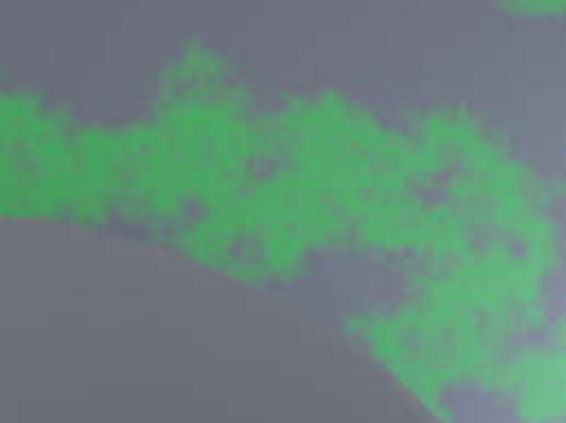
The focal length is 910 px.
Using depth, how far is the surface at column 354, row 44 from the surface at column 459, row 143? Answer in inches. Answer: 1.2
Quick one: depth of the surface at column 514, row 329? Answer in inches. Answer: 7
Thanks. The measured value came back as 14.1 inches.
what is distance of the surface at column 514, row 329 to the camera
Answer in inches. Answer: 14.1
